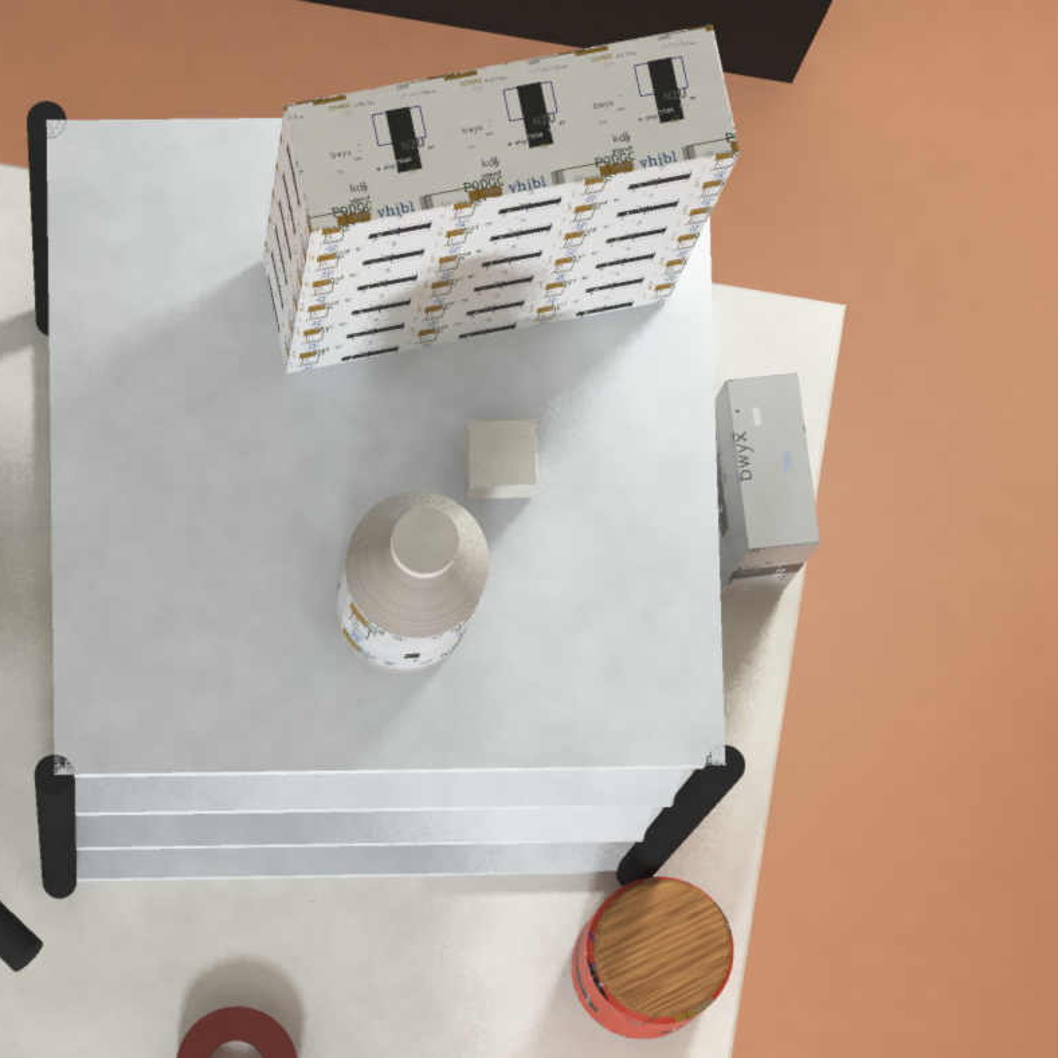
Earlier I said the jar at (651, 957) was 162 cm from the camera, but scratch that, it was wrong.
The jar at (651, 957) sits 329 cm from the camera.
